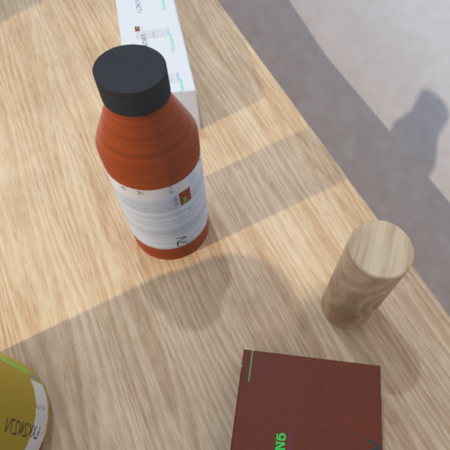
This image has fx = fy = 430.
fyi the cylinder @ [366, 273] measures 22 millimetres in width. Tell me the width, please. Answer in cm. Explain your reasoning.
Actual span ≈ 2.2 cm (as stated)
Answer: 2.2 cm
